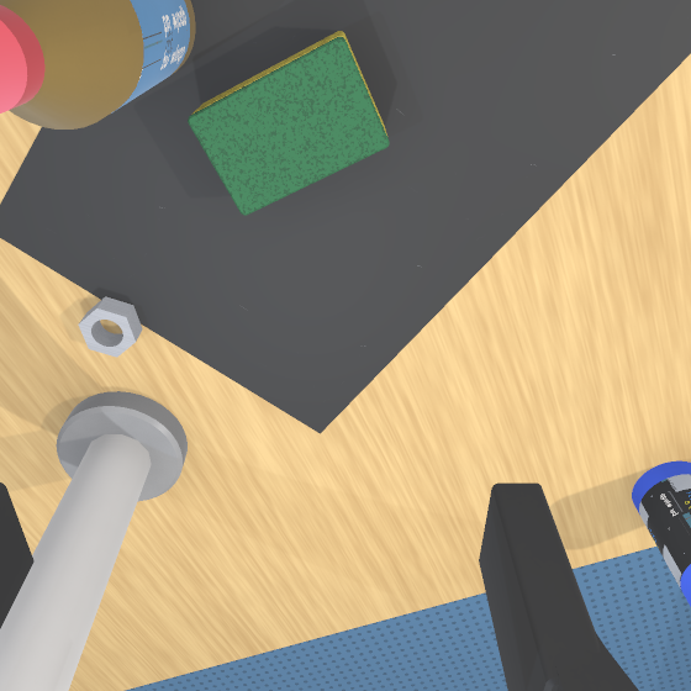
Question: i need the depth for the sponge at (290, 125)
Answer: 32.6cm

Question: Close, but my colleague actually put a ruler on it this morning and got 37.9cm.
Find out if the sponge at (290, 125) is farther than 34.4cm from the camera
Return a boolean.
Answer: true

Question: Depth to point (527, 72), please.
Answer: 40.7cm

